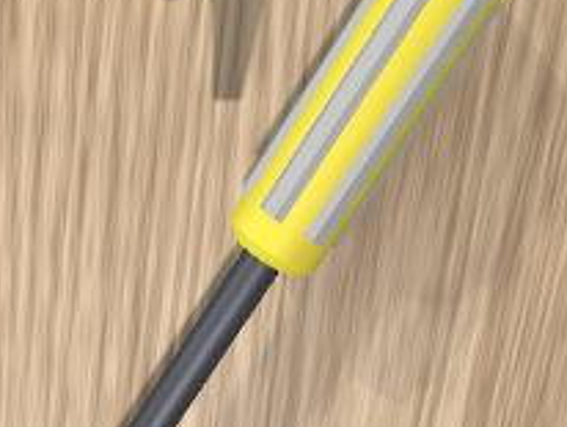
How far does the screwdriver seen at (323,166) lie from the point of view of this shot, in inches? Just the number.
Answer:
8
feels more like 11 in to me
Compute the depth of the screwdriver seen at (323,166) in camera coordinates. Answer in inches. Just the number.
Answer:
8
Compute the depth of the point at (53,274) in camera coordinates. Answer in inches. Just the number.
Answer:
9
